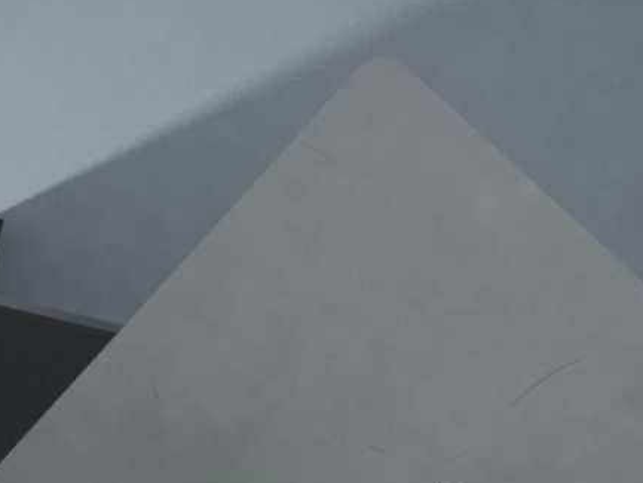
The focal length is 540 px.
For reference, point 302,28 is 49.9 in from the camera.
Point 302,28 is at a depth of 49.9 in.
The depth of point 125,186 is 48.2 in.
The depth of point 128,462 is 12.6 in.
